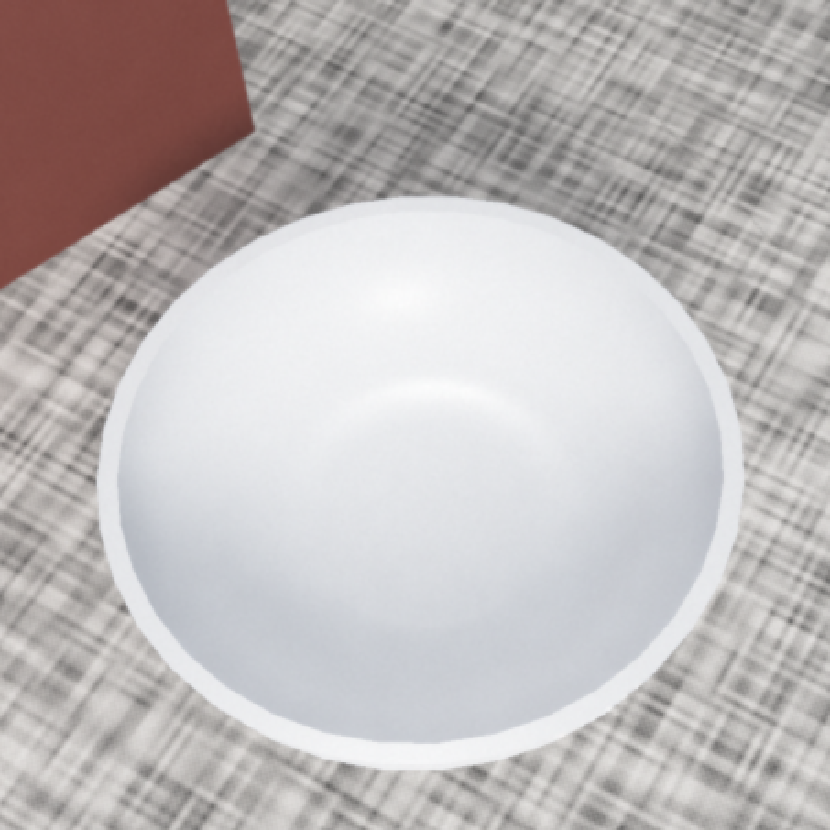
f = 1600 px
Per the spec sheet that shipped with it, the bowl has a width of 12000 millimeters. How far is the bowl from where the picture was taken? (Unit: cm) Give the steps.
12000 millimeters can't be right, so I'll go by the picture.
Real span ~ 9.6 cm
Endpoints: (98, 482), (742, 482)
Apparent span = 742 - 98 = 644 px
Distance from the camera = focal length * real span / apparent span = 1600 * 9.6 / 644 = 23.9 cm
